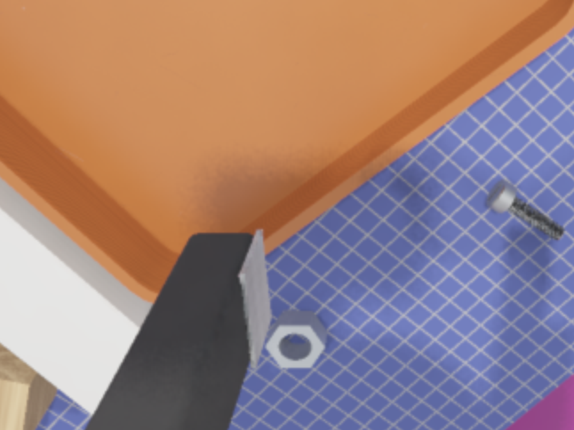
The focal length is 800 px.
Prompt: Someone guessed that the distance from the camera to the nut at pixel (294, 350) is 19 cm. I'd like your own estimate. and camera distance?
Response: 32.2 cm

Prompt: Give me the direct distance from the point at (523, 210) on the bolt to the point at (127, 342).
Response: 14.2 cm

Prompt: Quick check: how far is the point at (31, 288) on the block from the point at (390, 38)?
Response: 14 cm

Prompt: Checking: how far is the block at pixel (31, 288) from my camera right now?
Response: 28.4 cm

